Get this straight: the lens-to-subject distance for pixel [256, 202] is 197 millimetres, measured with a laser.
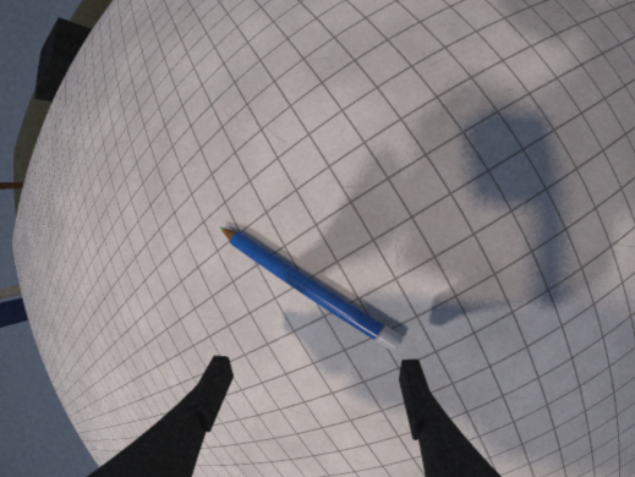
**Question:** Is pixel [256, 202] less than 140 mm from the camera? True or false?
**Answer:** False

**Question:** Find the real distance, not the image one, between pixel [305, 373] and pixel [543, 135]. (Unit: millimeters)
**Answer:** 219 mm

